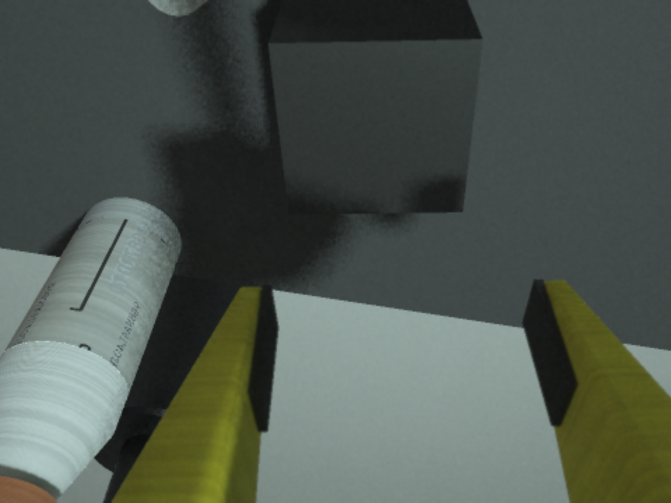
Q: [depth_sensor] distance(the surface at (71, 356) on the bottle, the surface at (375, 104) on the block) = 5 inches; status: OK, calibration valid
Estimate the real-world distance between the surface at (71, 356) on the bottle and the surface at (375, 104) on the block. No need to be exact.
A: 5 inches
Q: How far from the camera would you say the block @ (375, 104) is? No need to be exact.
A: The camera is 7 inches from the block @ (375, 104).
